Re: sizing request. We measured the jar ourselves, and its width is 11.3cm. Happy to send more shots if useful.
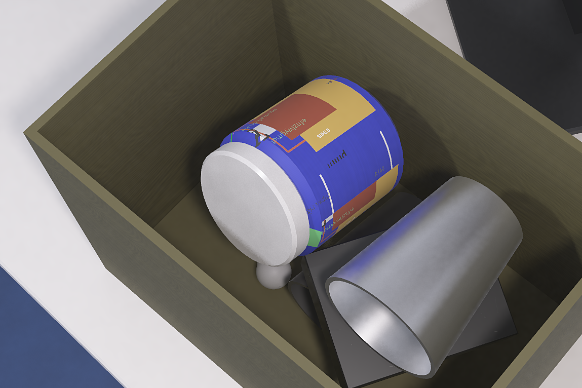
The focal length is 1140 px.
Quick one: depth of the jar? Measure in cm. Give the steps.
Physical size ≈ 11.3 cm (given)
Edges: (264, 111), (341, 229)
Apparent size = √((341 - 264)² + (229 - 111)²) = 141 px
Distance from the camera = focal length · physical size / apparent size = 1140 · 11.3 / 141 = 91.4 cm
